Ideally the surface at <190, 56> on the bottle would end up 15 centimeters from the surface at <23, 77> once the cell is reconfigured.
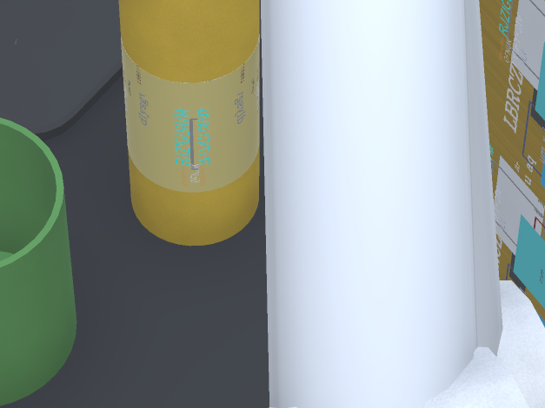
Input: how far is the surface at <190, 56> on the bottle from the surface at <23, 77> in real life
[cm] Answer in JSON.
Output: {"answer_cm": 17.5}
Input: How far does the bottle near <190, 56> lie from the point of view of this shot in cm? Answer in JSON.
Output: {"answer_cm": 105.8}
